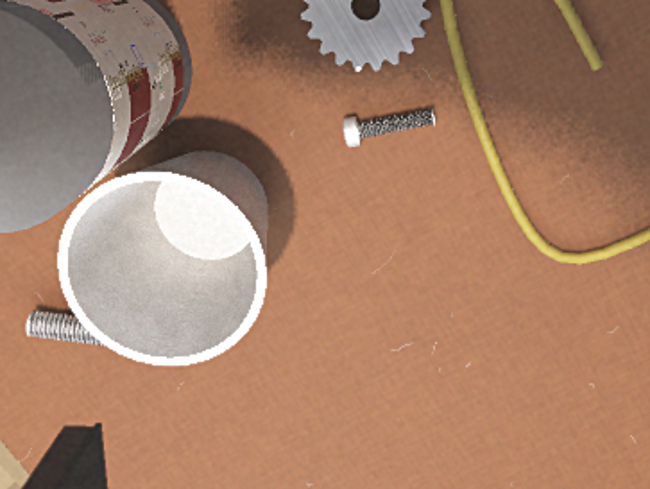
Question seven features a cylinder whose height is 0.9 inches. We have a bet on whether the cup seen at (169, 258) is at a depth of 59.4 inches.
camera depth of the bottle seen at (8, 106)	9.3 inches
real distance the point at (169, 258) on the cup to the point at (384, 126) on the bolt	4.2 inches
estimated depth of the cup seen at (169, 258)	15.1 inches
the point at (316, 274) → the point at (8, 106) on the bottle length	7.3 inches
